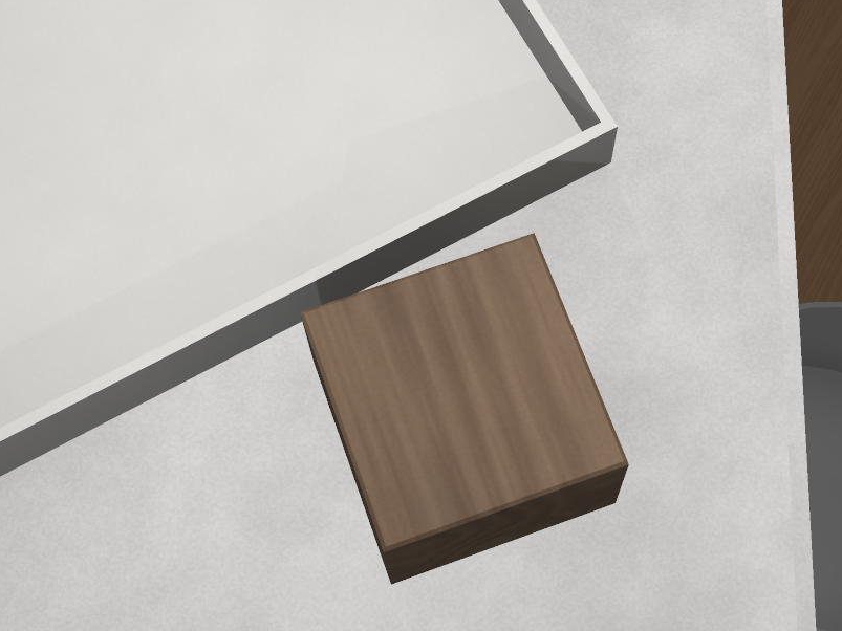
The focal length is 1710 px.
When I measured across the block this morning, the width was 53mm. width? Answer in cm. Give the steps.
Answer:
True size = 5.3 cm, as given
So the width is 5.3 cm.
